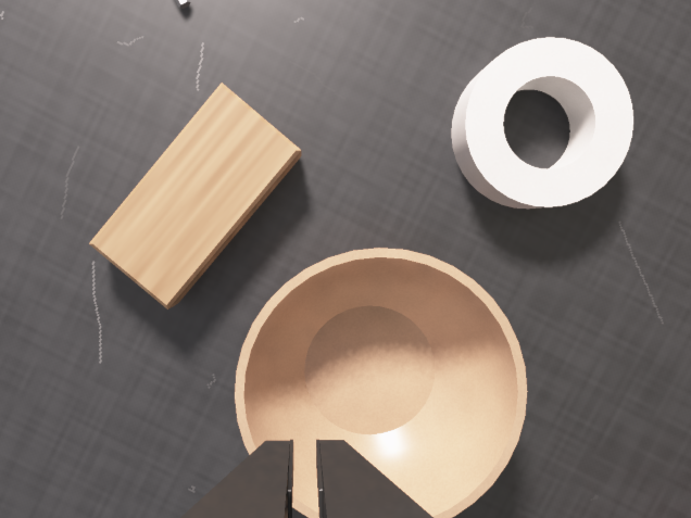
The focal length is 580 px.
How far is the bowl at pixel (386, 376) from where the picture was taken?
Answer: 221 millimeters
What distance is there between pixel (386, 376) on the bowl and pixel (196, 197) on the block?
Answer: 97 millimeters
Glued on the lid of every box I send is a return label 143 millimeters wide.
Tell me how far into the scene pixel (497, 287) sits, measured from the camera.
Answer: 227 millimeters
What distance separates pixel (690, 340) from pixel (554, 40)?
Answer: 126 millimeters
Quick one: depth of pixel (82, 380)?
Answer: 216 millimeters
